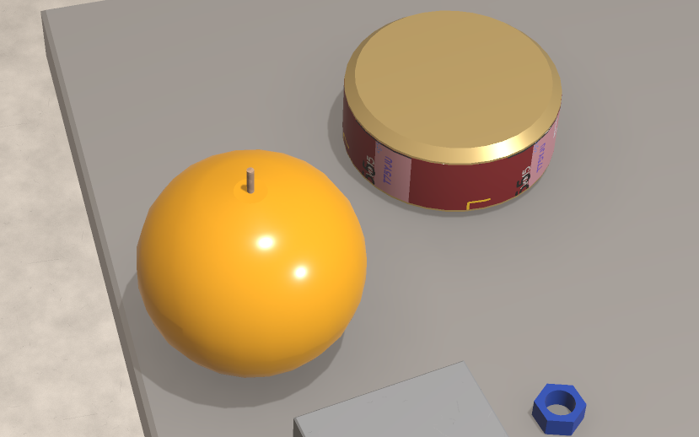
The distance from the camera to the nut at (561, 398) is 66.8 cm.
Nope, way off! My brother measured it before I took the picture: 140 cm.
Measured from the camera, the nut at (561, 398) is 140 cm away.
